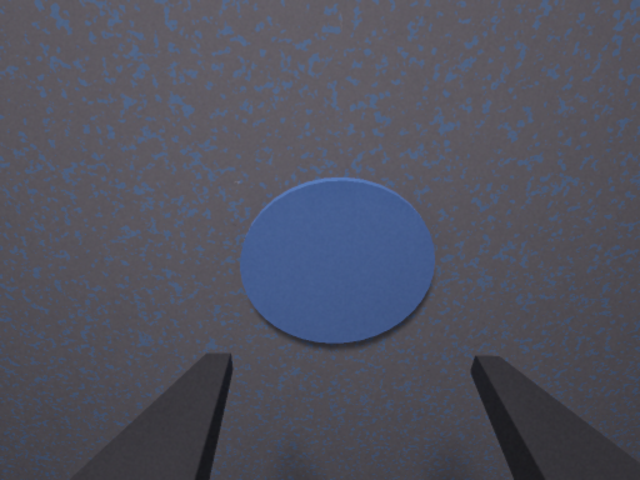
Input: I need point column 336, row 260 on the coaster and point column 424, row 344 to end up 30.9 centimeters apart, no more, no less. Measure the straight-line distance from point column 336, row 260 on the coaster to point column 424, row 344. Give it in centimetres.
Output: 7.8 cm
